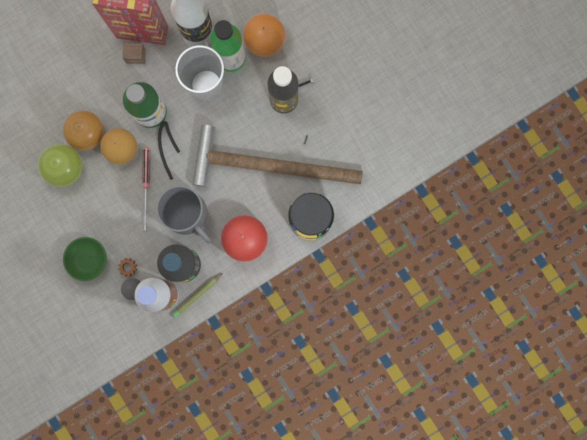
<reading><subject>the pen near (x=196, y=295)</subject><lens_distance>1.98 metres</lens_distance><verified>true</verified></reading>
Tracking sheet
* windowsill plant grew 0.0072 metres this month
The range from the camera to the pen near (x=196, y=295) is 1.98 metres.
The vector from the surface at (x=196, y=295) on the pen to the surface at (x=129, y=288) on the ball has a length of 0.16 metres.
